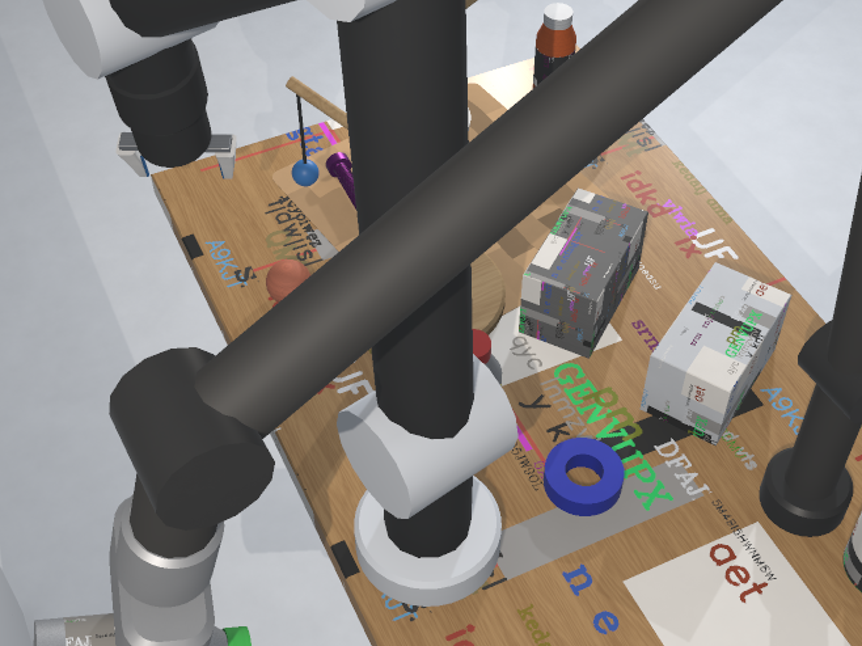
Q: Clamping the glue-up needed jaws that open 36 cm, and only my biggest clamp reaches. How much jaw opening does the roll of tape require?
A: approximately 6.5 cm
